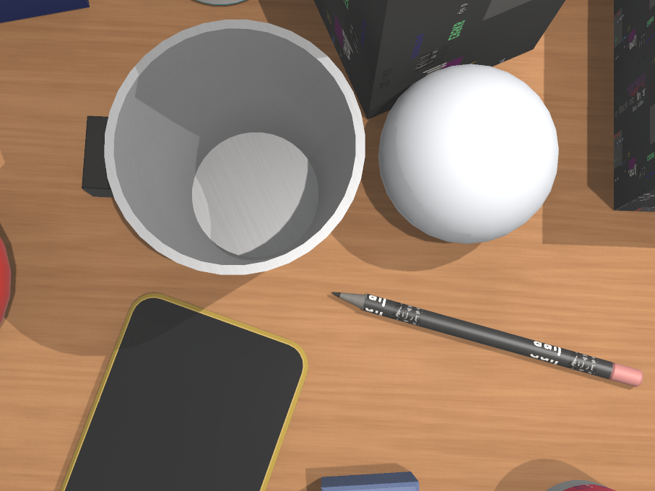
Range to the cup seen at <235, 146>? around 15.4 inches
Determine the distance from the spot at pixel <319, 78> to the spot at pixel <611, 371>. around 6.5 inches
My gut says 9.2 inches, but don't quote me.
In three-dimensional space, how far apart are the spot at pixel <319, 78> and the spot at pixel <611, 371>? around 6.5 inches
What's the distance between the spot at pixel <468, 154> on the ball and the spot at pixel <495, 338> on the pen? around 3.4 inches
